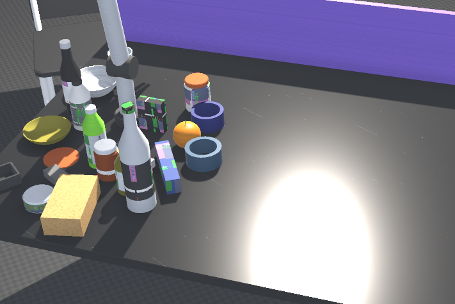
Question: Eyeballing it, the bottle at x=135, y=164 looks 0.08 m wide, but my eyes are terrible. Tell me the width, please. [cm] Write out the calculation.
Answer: Distance from the camera ≈ 214.8 cm
Edge pixels: (120, 159), (149, 154)
Size in pixels = √((149 - 120)² + (159 - 154)²) = 29 px
Focal length ≈ 870 px
Physical size = distance from the camera × size in pixels / focal length = 214.8 × 29 / 870 = 7.2 cm
